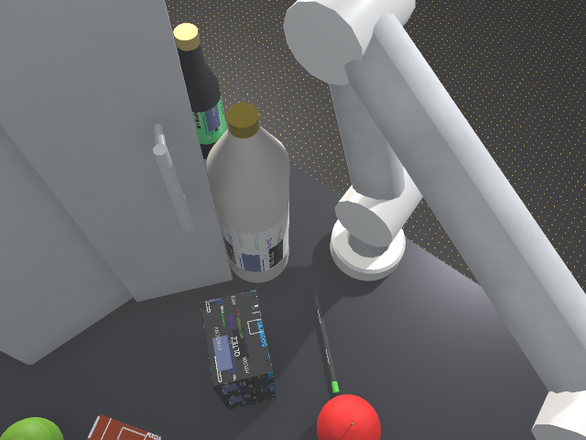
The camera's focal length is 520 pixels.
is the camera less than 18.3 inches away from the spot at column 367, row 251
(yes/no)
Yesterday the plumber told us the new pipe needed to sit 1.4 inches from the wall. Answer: No.
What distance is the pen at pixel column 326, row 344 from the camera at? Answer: 26.8 inches.
